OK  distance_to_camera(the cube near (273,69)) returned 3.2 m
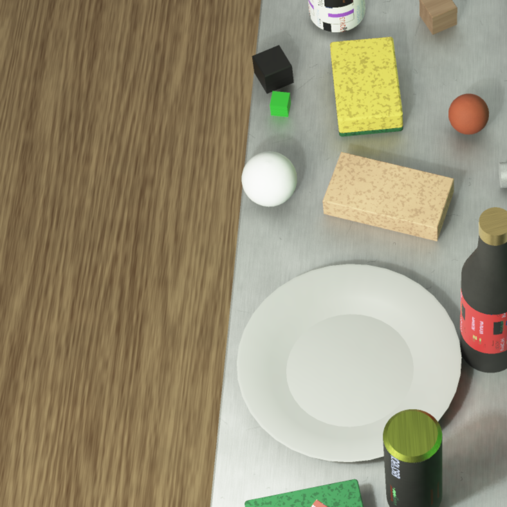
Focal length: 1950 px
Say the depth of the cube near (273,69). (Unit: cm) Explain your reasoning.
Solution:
Distance ≈ 320.0 cm (from the question)
There's nothing to calculate: the depth is 320.0 cm.
